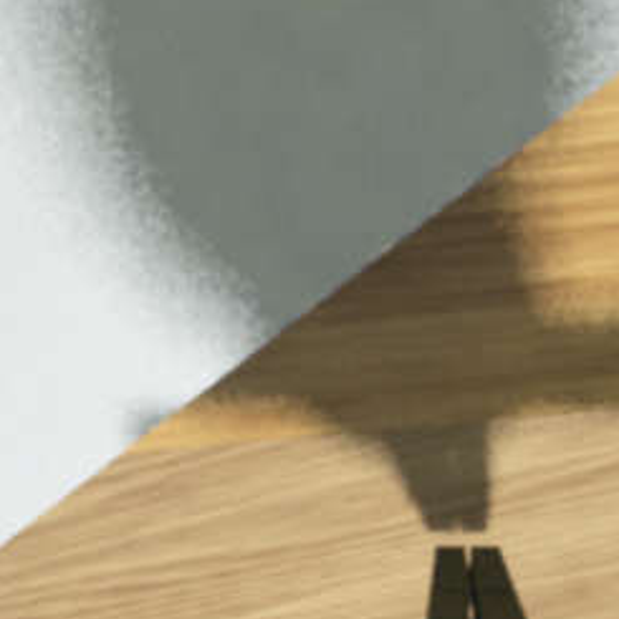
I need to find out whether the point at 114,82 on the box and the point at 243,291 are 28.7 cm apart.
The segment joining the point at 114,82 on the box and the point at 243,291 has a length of 3.9 cm.
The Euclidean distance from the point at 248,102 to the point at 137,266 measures 3.5 cm.
